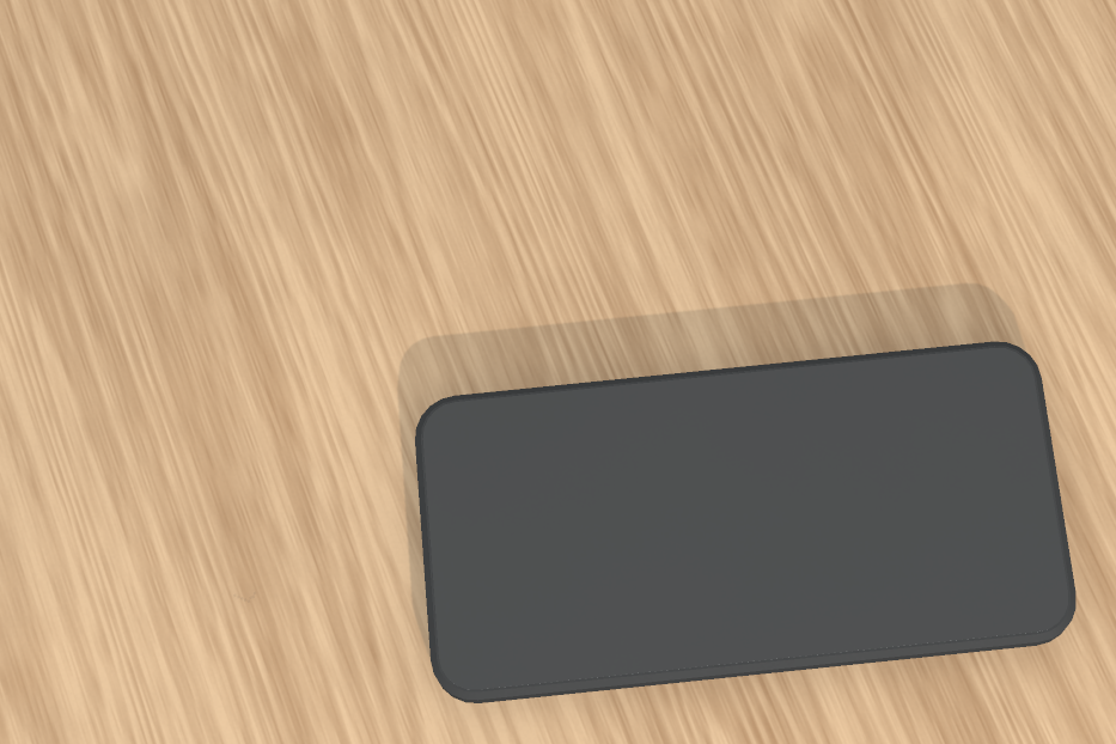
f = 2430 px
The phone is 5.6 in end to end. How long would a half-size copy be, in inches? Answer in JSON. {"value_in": 2.8}
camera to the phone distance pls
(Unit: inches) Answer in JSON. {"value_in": 21.3}
